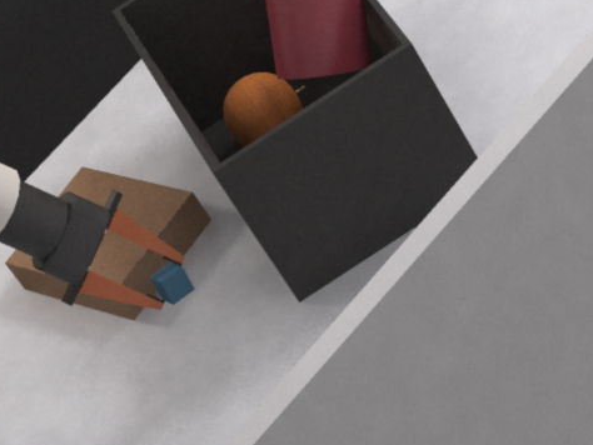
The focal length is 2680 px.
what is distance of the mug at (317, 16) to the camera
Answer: 2.32 m
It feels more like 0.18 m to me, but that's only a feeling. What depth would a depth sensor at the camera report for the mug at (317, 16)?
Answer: 2.32 m
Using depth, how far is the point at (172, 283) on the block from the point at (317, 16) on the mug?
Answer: 0.26 m
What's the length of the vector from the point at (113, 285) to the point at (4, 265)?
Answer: 0.35 m
